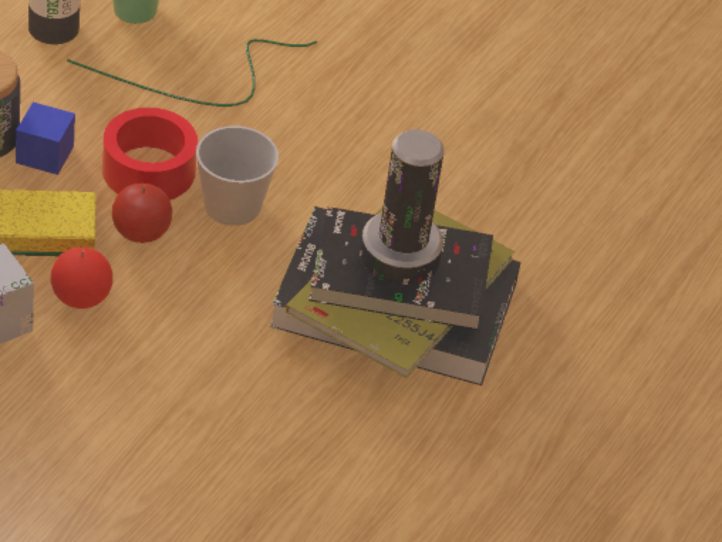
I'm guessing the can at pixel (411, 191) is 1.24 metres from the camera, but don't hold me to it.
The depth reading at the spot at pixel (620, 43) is 3.2 metres.
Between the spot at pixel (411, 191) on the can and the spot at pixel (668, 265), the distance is 0.39 metres.
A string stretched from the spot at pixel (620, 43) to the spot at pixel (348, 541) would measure 0.86 metres.
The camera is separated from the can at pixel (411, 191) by 2.69 metres.
